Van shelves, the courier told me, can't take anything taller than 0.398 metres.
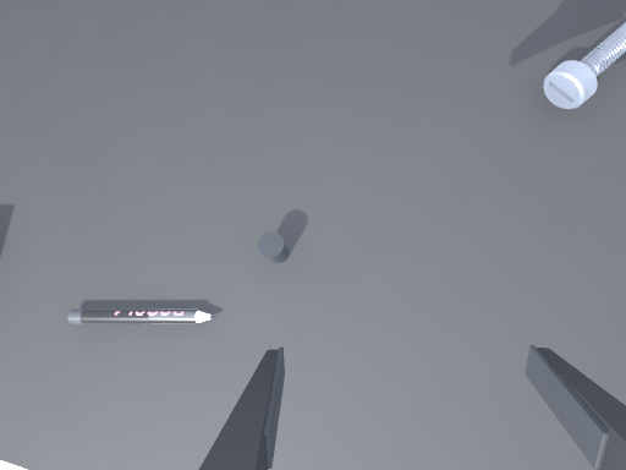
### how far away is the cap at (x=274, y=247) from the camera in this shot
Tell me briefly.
That's 0.335 metres.

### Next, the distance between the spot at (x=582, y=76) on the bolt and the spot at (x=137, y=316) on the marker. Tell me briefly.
~0.426 metres

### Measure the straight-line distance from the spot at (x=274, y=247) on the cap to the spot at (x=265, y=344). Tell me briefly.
About 0.084 metres, straight-line.

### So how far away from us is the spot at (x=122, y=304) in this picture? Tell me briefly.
About 0.371 metres.

